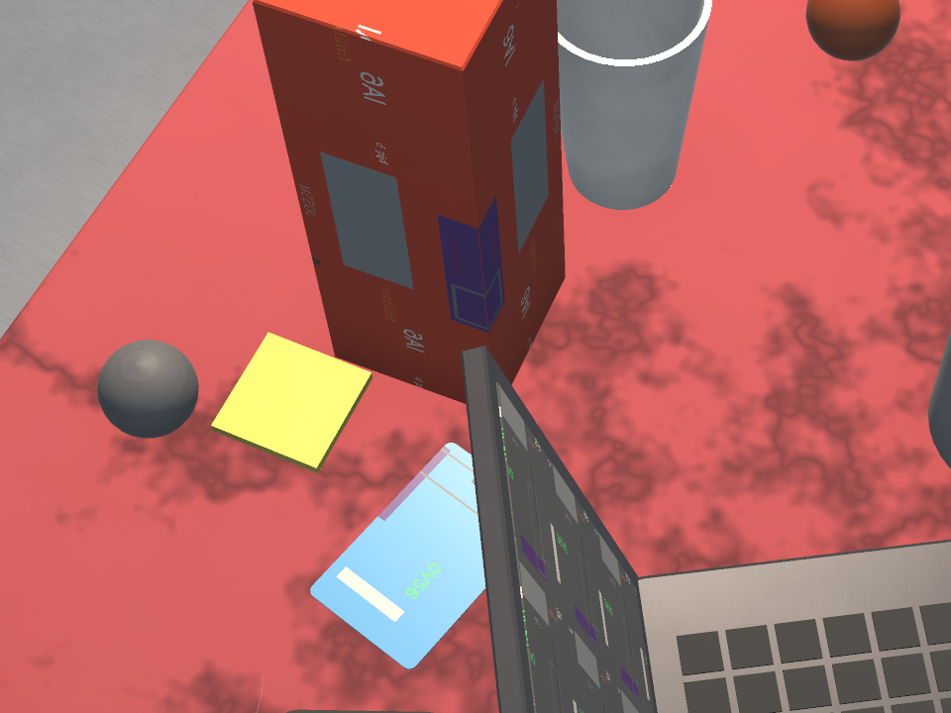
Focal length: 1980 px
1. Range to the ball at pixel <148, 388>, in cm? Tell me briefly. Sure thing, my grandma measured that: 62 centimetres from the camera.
That's 62 centimetres.
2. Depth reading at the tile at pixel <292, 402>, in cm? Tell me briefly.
Depth: 65 centimetres.
